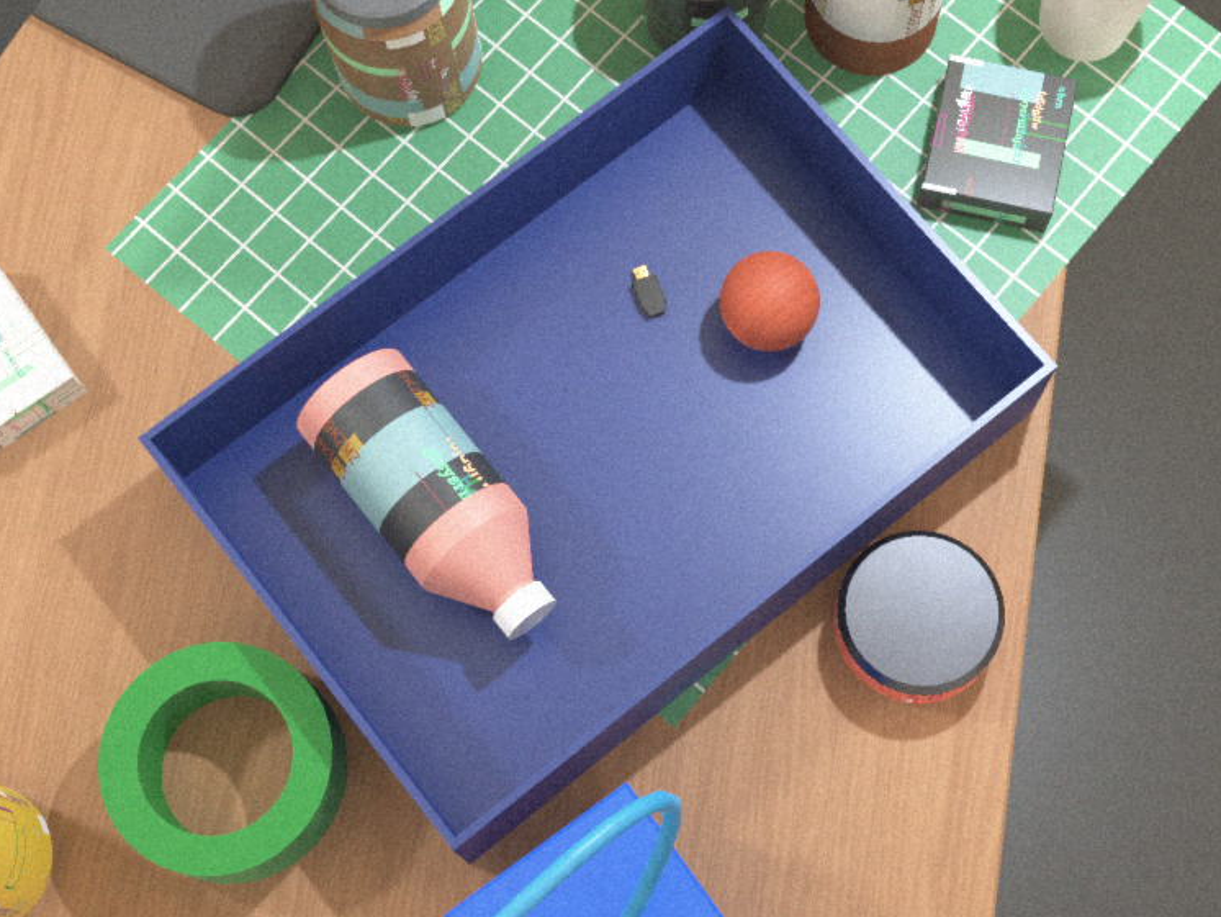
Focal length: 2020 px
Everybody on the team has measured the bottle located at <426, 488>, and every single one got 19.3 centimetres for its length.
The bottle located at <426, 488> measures 7.8 centimetres across.
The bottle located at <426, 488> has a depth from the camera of 120.2 centimetres.
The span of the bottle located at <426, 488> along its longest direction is 19.3 centimetres.
